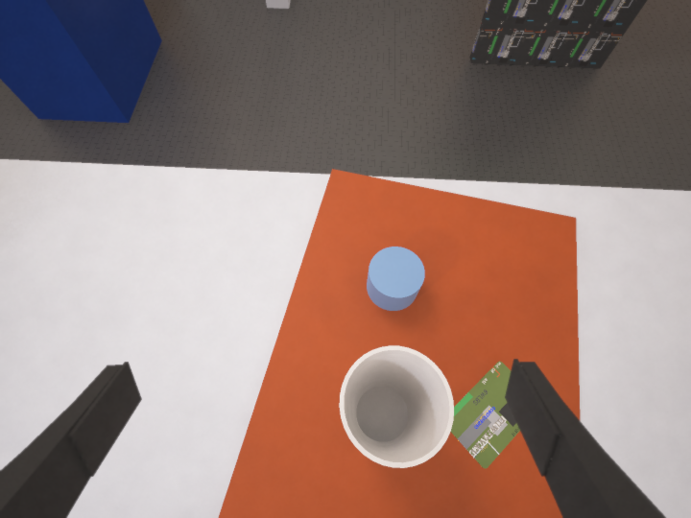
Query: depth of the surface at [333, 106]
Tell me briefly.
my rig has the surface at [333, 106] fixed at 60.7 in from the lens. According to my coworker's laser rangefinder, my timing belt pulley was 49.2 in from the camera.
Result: That's 60.7 in.
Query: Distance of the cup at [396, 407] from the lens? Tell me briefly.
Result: That's 12.4 in.
